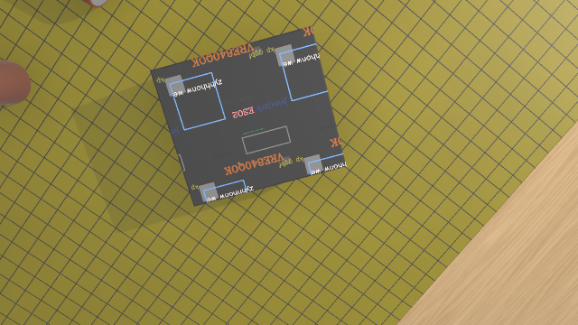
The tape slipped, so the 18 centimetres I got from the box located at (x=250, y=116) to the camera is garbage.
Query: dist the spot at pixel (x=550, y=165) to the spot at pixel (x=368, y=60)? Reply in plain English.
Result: I get 100.9 centimetres.
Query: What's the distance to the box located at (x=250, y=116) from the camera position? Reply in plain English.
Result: Roughly 21.3 centimetres from the viewpoint.
